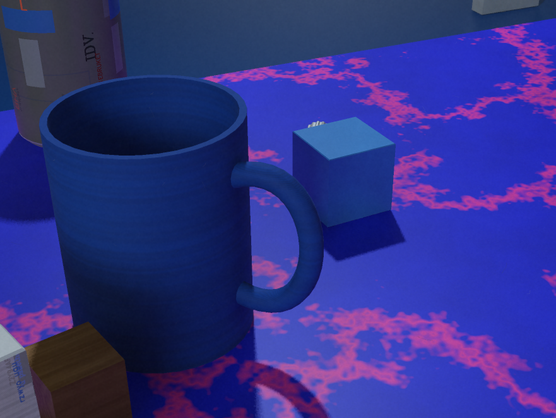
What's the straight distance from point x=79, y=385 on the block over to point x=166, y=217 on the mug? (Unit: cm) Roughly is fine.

7 centimeters

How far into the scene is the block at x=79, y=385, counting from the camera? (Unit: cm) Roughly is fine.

32 centimeters

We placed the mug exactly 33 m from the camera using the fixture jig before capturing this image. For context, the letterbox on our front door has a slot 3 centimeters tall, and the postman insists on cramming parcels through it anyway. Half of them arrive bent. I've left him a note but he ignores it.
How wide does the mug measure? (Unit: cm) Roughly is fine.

10 centimeters

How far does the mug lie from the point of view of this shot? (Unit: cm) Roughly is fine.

I think there's been a mix-up: it looks like 33 centimeters, not 33 m.

